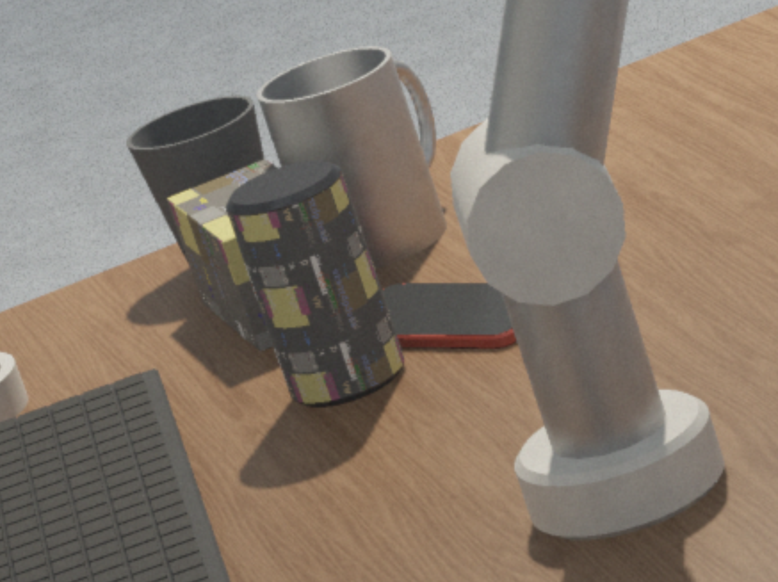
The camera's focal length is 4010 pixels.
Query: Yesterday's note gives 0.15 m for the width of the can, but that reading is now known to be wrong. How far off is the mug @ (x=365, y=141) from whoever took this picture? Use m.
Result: 2.36
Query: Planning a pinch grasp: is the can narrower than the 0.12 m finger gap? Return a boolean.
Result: True
